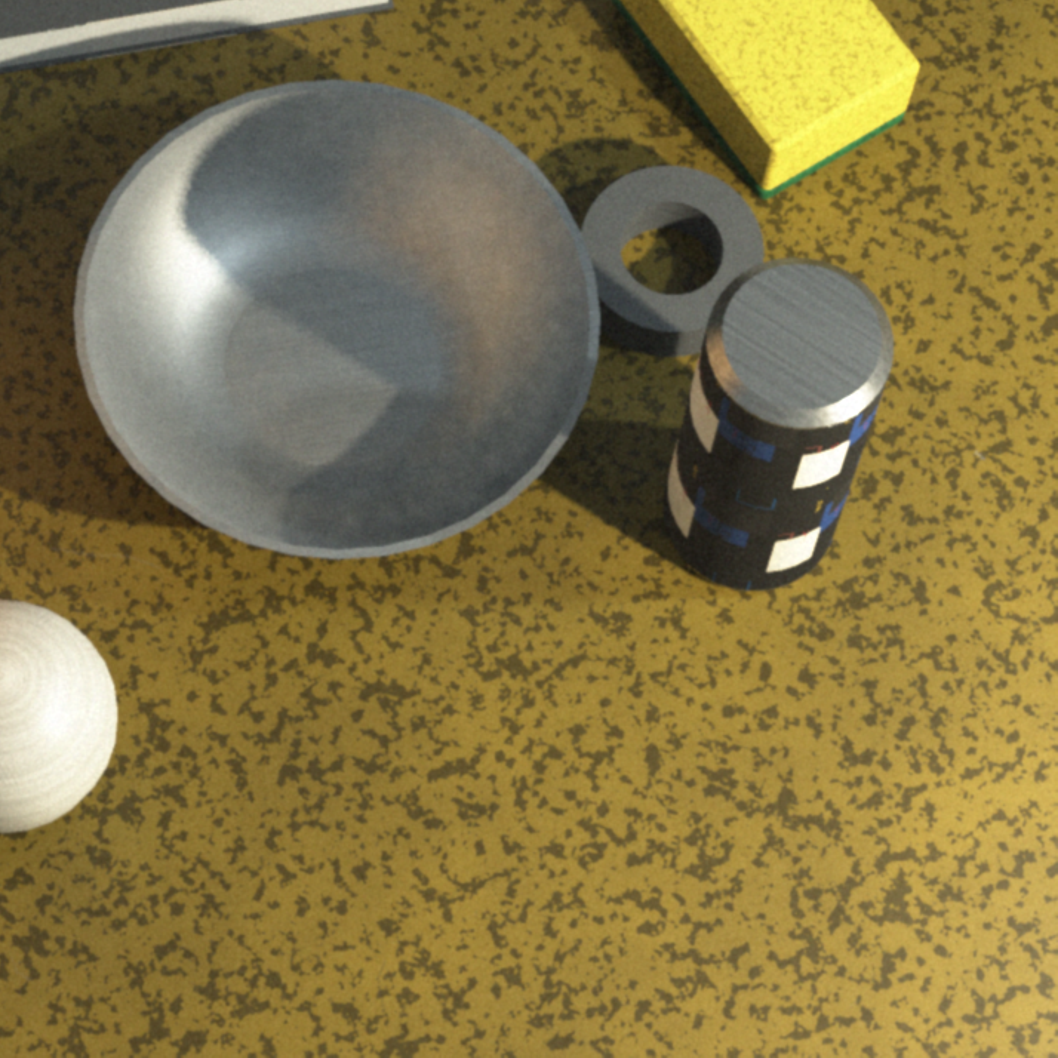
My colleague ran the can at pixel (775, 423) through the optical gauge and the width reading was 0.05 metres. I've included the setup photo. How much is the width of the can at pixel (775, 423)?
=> 0.05 metres.
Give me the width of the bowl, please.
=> 0.15 metres.
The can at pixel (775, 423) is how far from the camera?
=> 1.37 metres.
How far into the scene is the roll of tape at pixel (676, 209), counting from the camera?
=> 1.52 metres.
